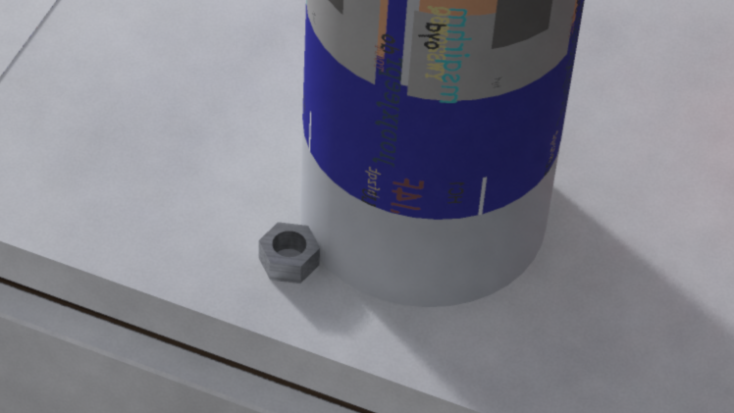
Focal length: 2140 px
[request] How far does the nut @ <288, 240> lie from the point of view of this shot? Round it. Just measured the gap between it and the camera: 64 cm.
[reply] 64 cm
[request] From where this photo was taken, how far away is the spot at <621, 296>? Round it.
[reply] 64 cm
